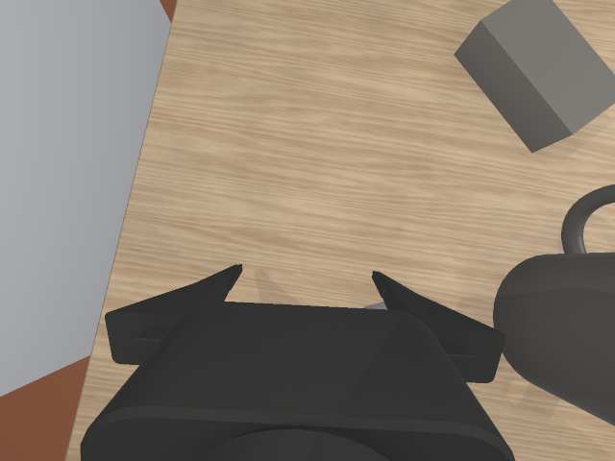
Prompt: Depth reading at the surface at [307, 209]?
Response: Relative to the camera, the surface at [307, 209] sits at a depth of 18.1 cm.

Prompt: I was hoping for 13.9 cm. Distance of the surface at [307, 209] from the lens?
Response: Relative to the camera, the surface at [307, 209] sits at a depth of 18.1 cm.

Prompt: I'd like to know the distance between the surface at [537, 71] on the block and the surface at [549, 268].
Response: In the real scene, the surface at [537, 71] on the block and the surface at [549, 268] are separated by 12.4 cm, point to point.

